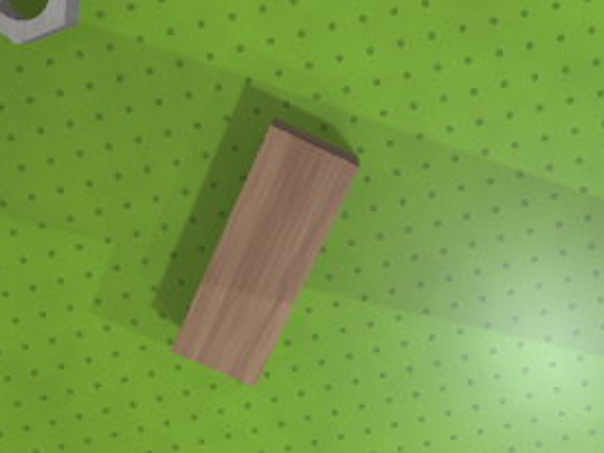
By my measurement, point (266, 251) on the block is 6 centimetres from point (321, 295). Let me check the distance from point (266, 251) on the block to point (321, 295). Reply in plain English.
I get 6 centimetres.
